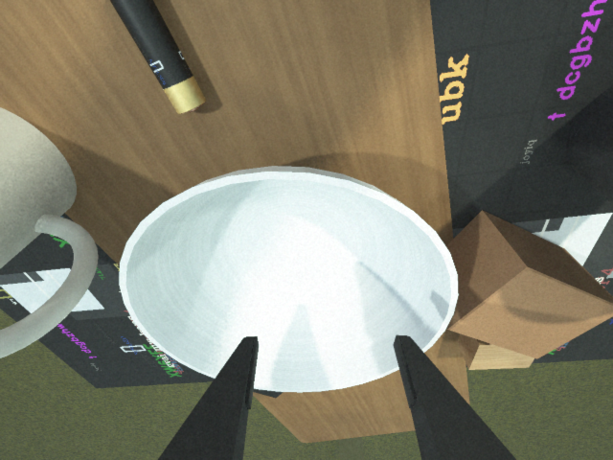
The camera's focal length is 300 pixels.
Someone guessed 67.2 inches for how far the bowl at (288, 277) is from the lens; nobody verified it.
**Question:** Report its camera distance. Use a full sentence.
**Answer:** The camera is separated from the bowl at (288, 277) by 8.3 inches.

